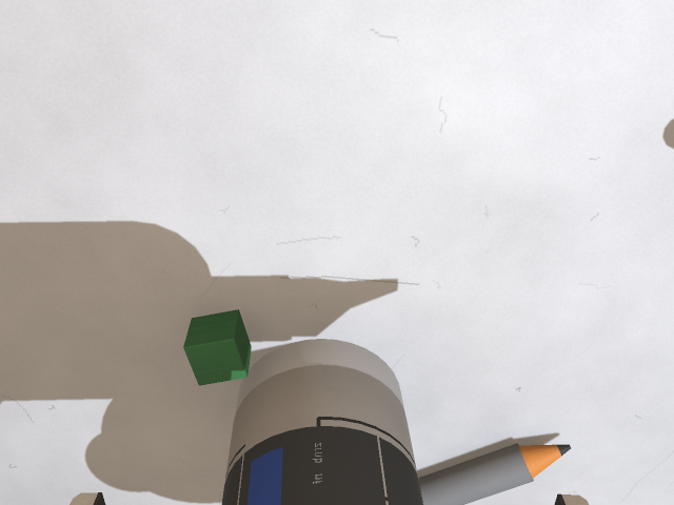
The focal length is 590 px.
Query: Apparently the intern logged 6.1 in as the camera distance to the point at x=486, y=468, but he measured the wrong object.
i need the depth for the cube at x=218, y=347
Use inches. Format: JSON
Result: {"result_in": 7.9}
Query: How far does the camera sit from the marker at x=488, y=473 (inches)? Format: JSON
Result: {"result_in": 9.6}
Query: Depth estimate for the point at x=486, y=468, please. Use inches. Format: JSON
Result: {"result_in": 9.7}
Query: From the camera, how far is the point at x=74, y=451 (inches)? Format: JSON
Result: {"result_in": 9.7}
